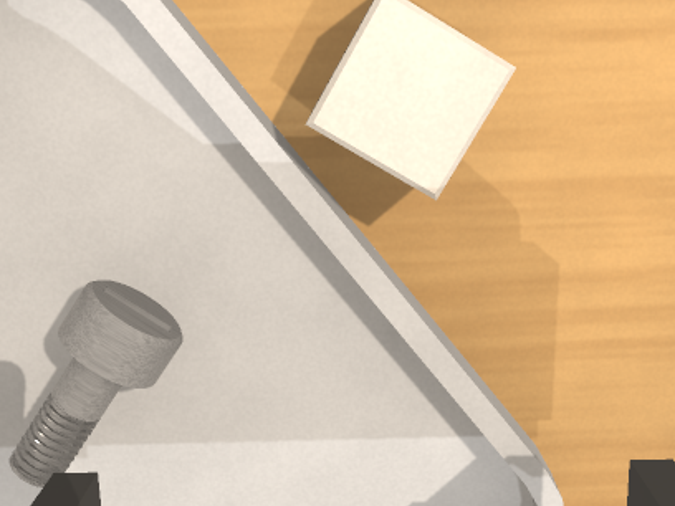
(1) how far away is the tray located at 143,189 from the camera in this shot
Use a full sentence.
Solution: The distance between the lens and the tray located at 143,189 is 0.174 m.
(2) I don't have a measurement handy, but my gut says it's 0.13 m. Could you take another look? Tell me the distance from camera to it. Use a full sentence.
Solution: The camera sees the tray located at 143,189 at a depth of 0.174 m.
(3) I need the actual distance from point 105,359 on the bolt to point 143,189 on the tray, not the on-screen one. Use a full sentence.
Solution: The 3D distance between point 105,359 on the bolt and point 143,189 on the tray comes to 0.032 m.
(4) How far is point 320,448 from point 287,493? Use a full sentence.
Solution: The direct distance between point 320,448 and point 287,493 works out to 0.012 m.
